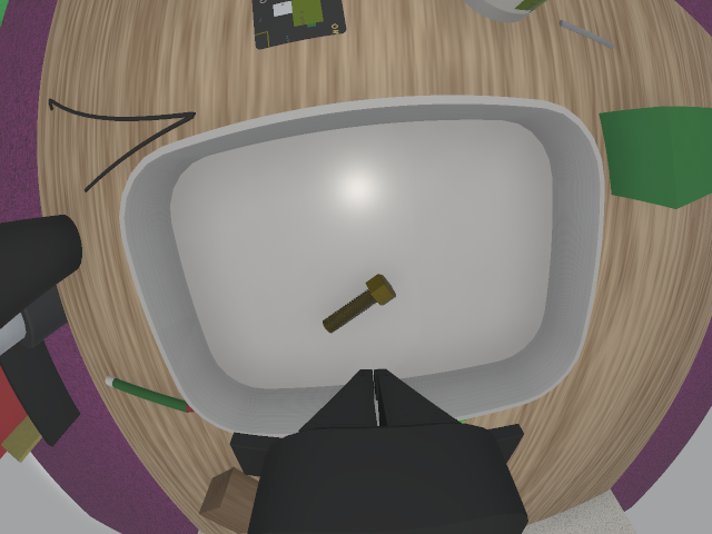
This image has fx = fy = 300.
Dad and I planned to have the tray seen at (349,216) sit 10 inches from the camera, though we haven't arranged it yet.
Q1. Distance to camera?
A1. 6.5 inches

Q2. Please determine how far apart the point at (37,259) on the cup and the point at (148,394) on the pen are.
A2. 6 inches

